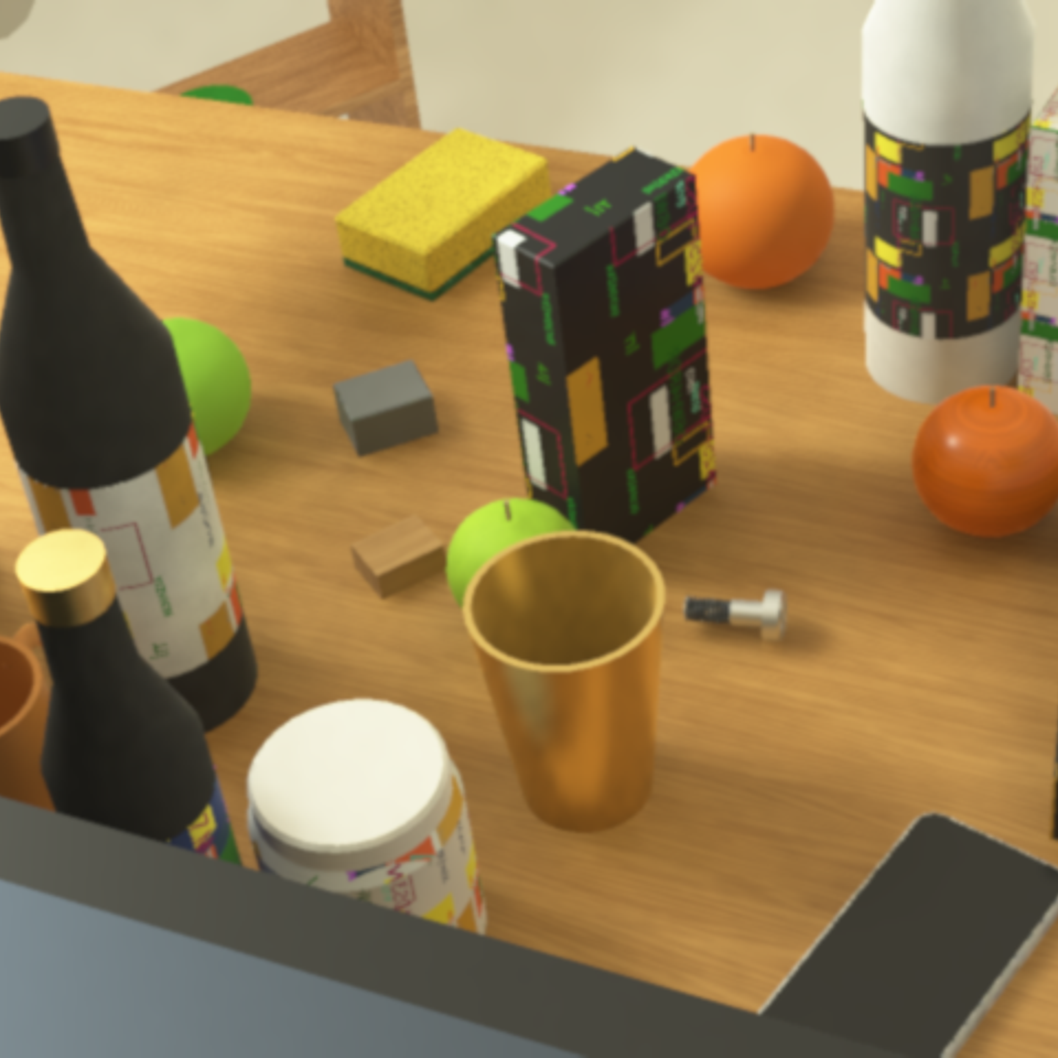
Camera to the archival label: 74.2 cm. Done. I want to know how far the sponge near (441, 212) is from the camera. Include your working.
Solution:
Actual size ~ 11.4 cm
Opposite edges: (365, 273), (527, 152)
Size in the image = sqrt((527 - 365)**2 + (273 - 152)**2) = 202 px
Focal length ~ 2300 px
Depth = focal length * actual size / size in the image = 2300 * 11.4 / 202 = 129.8 cm
